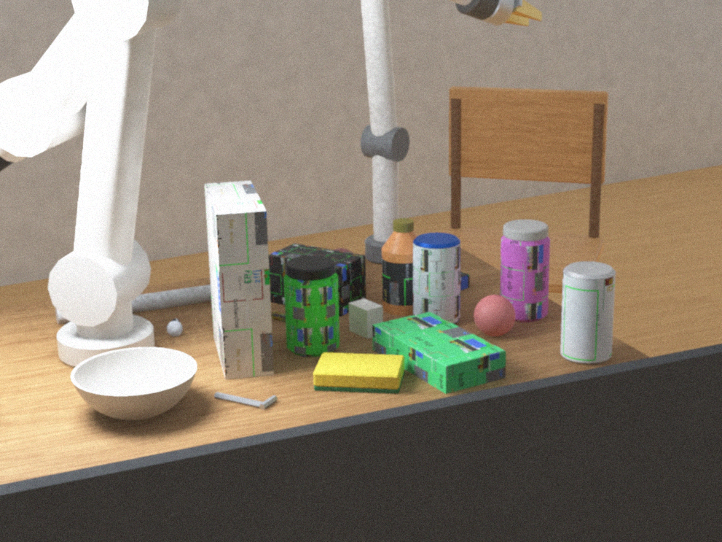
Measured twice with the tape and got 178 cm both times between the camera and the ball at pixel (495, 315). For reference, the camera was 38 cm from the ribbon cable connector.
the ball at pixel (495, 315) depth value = 178 cm
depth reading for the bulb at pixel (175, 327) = 183 cm
